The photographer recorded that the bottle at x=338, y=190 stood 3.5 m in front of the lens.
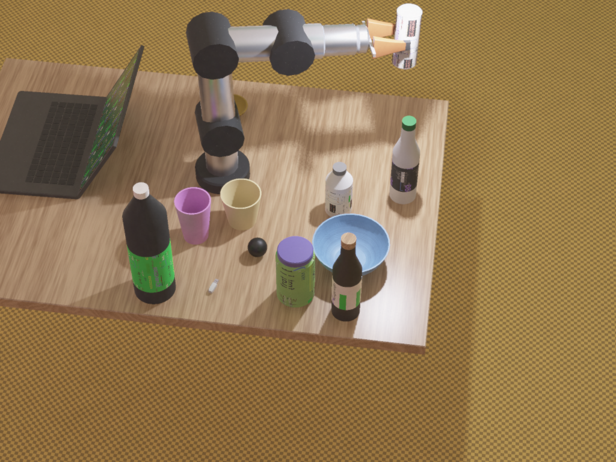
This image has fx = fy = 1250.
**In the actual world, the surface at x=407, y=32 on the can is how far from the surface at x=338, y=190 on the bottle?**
0.48 m

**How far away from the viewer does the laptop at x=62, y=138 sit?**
The camera is 3.77 m from the laptop at x=62, y=138.

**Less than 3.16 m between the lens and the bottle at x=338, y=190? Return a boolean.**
false

